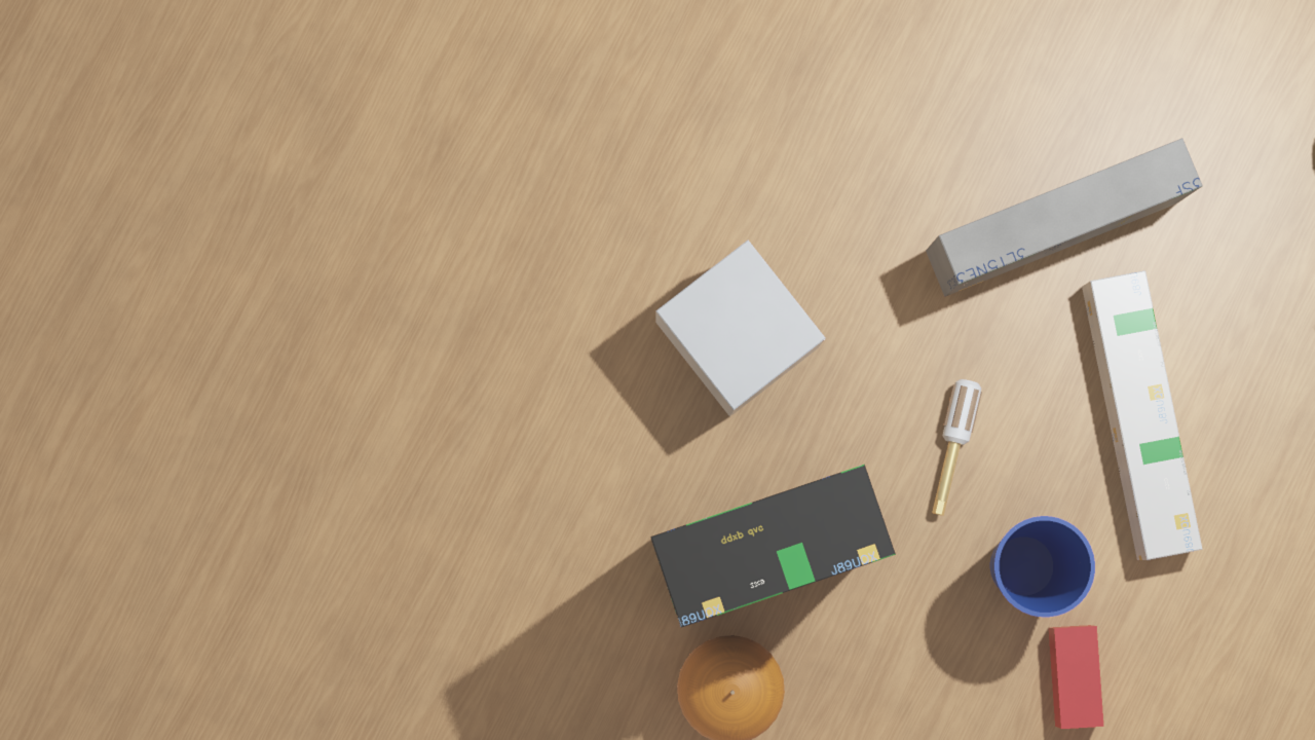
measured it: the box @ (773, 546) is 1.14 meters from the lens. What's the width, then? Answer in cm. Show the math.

Depth = 114.0 cm (as stated)
Edge pixels: (757, 501), (788, 590)
Span in the image = √((788 - 757)² + (590 - 501)²) = 94 px
Focal length ≈ 2500 px
Actual span = depth · span in the image / focal length = 114.0 · 94 / 2500 = 4.3 cm
